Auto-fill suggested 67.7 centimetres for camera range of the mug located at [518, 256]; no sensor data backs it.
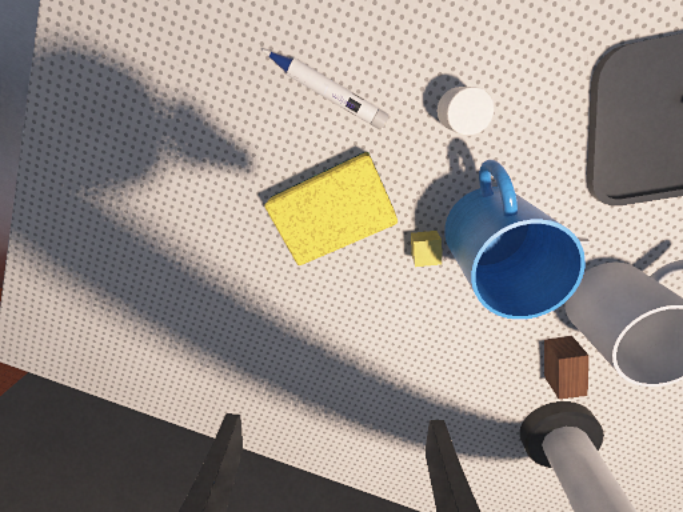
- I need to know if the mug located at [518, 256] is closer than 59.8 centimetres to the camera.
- yes
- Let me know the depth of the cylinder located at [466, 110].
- 31.2 centimetres
